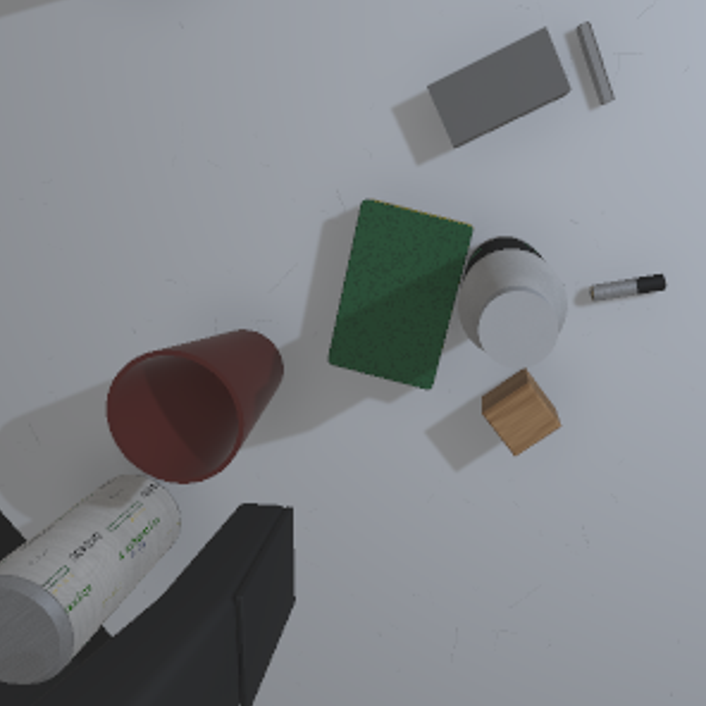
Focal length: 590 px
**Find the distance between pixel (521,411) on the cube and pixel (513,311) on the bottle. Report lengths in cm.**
15 cm.

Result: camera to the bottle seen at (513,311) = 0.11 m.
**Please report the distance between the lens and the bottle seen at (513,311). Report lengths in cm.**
11 cm.

